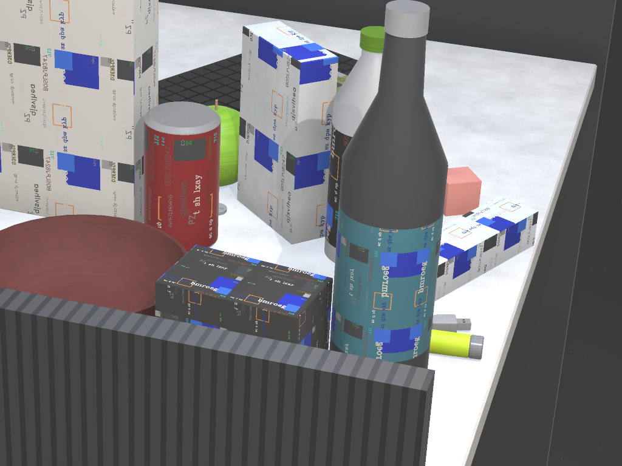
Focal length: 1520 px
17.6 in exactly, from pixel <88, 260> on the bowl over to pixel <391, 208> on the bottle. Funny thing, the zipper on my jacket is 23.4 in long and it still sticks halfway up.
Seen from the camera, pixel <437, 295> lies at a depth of 67.2 in.
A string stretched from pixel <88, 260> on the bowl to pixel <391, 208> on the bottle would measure 17.6 in.
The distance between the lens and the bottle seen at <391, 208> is 55.6 in.
